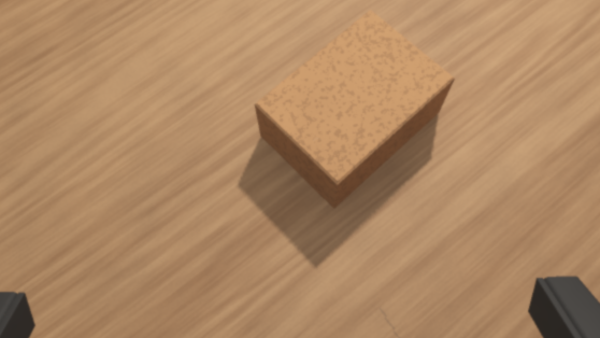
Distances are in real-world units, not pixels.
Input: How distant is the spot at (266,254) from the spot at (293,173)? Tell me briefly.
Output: The distance is about 3.5 cm.
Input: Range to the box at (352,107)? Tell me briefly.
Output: Approximately 20.3 cm.
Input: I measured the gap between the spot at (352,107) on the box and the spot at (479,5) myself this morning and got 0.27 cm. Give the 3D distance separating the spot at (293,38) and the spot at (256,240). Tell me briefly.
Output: I'd say 9.4 cm.
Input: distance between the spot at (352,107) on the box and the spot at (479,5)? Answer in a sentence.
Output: Roughly 9.6 cm. The 0.27 cm figure must have the wrong number or unit.
